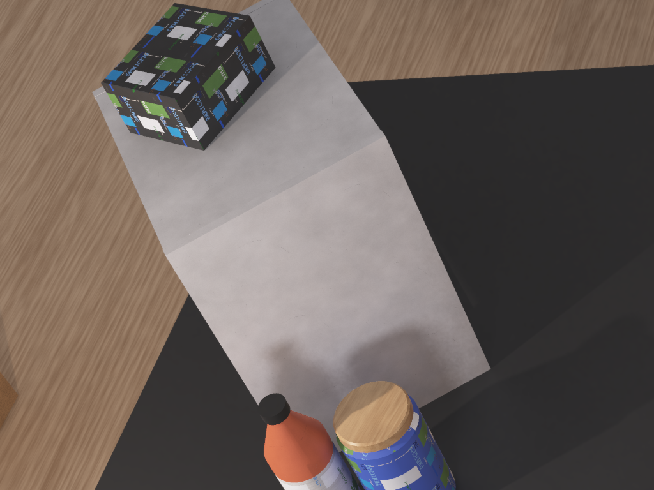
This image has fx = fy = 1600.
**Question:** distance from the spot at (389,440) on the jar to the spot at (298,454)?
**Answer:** ~9 cm.

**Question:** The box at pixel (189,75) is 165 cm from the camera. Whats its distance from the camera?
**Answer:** 165 cm.

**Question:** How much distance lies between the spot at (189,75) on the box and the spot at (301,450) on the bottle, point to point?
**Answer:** ~40 cm.

